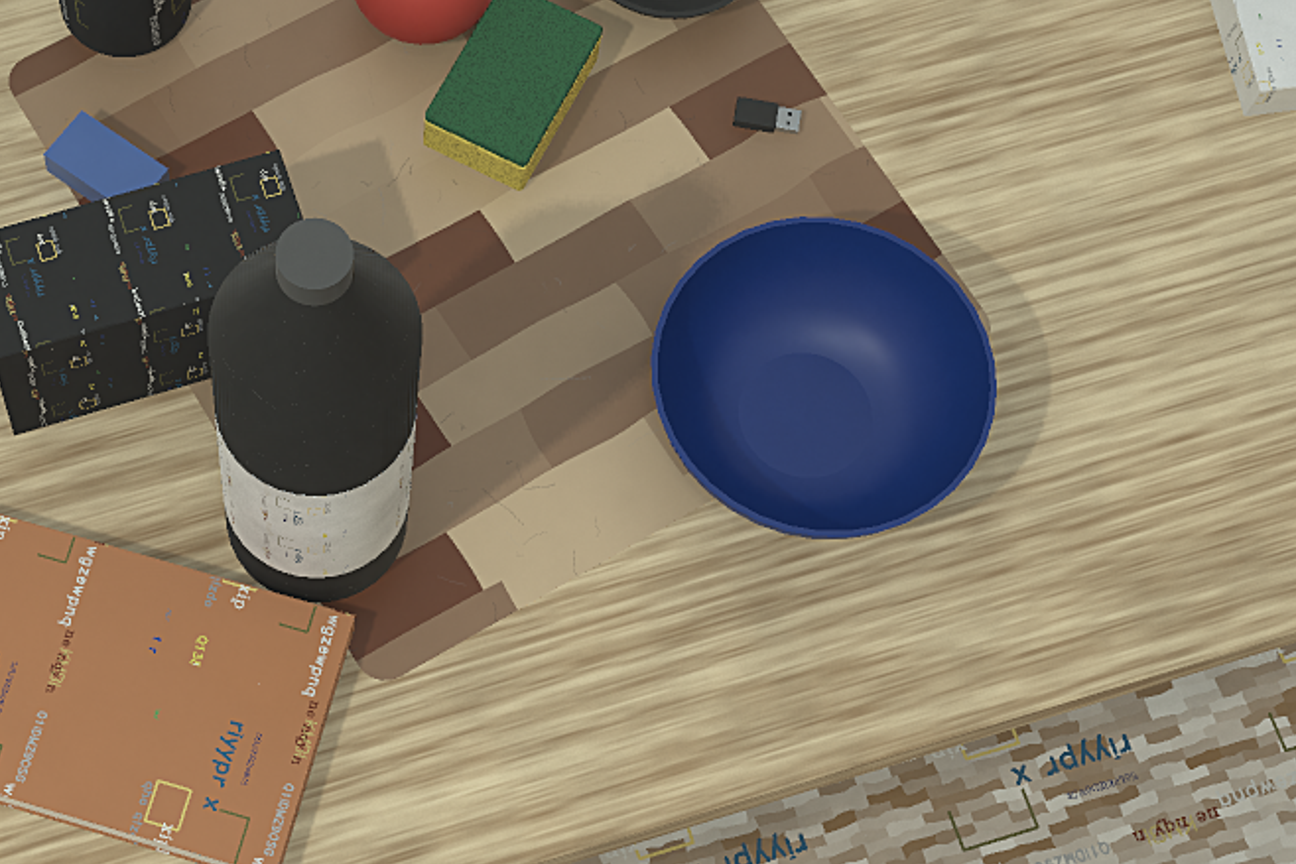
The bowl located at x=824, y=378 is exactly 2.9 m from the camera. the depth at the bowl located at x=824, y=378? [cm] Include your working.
Depth ~ 290.0 cm (from the question)
So the depth is 290.0 cm.
